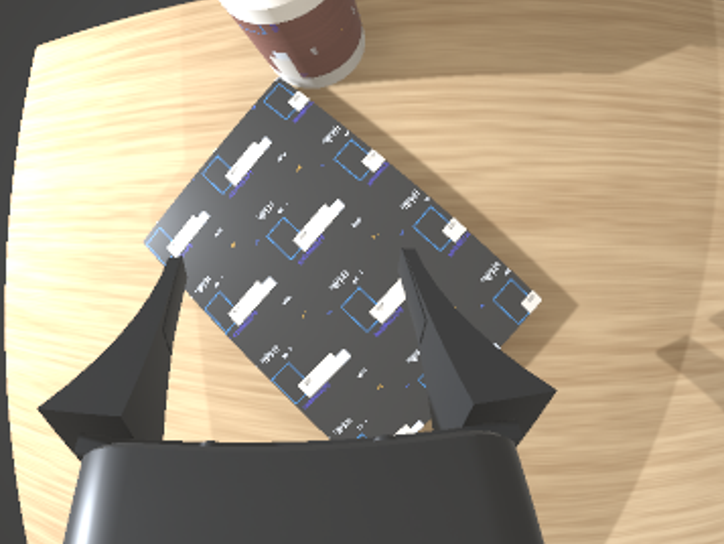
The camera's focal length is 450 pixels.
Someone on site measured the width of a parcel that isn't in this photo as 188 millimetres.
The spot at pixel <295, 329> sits 235 millimetres from the camera.
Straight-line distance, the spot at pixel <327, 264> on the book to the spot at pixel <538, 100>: 150 millimetres.
